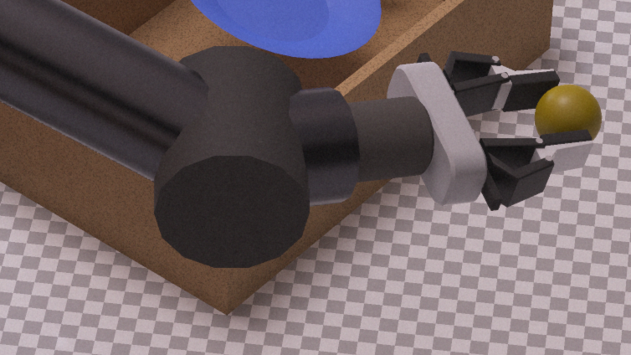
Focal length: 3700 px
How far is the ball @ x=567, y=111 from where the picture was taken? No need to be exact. Approximately 8 ft.
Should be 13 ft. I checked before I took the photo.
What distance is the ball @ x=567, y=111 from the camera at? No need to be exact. 13 ft.
